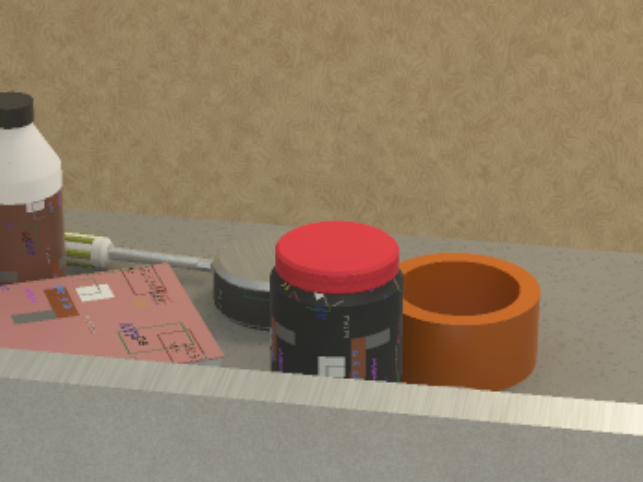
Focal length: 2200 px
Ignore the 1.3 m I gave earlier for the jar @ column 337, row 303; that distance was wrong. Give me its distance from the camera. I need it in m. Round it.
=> 1.2 m.
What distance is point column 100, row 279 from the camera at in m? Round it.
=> 1.4 m.
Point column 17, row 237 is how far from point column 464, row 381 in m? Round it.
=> 0.3 m.
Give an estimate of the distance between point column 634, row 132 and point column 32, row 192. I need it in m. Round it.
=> 0.6 m.
